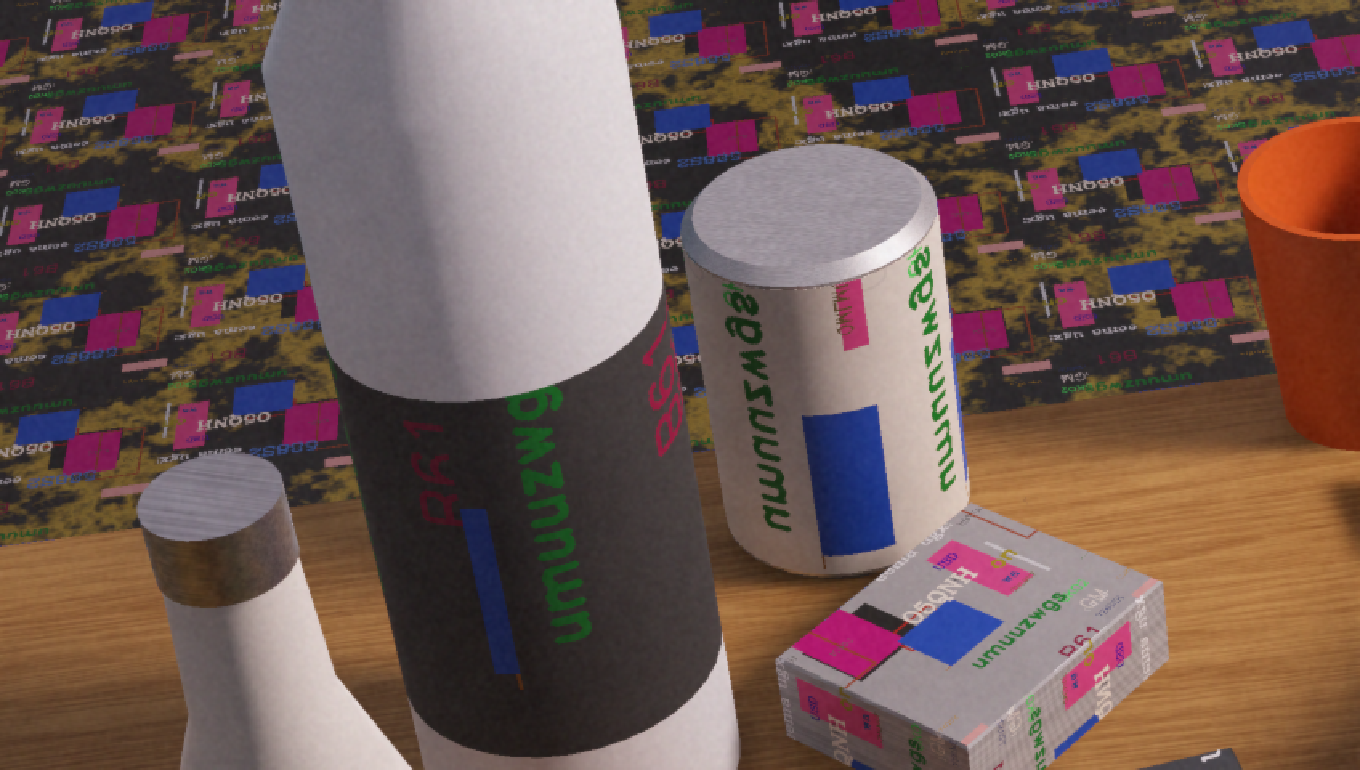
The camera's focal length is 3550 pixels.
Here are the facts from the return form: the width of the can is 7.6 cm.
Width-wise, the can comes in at 7.6 cm.
